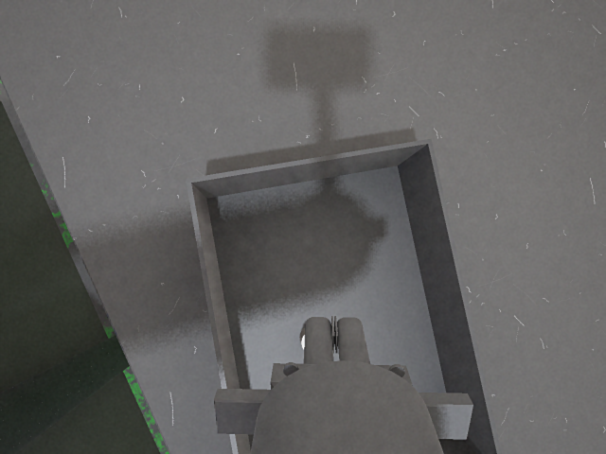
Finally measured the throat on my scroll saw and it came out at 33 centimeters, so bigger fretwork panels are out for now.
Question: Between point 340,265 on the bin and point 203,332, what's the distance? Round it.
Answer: 13 centimeters

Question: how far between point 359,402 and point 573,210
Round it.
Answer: 36 centimeters

